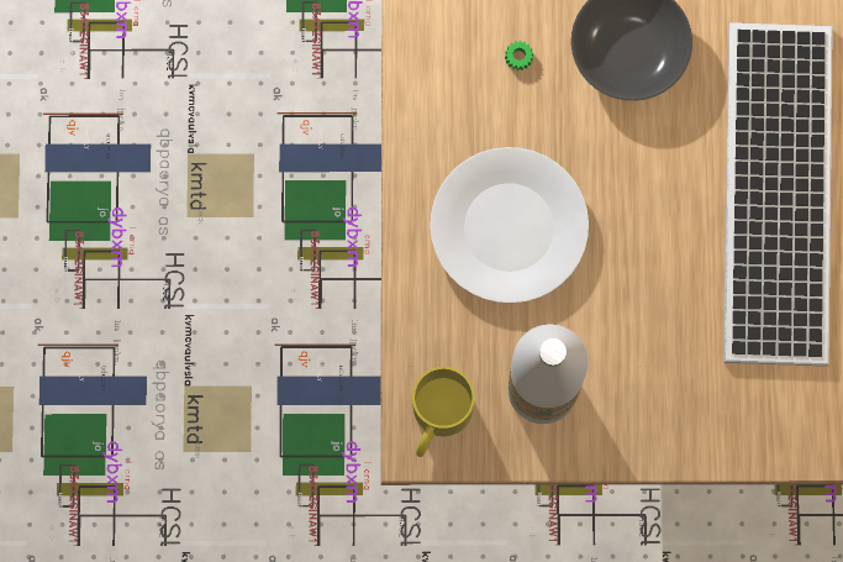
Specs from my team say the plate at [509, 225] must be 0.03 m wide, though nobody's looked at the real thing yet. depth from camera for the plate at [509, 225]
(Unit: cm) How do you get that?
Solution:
Physical span ≈ 19.6 cm
Endpoints: (431, 224), (588, 224)
Apparent span = 588 − 431 = 157 px
Focal length ≈ 2800 px
Distance from the camera = focal length × physical span ÷ apparent span = 2800 × 19.6 ÷ 157 = 349.6 cm
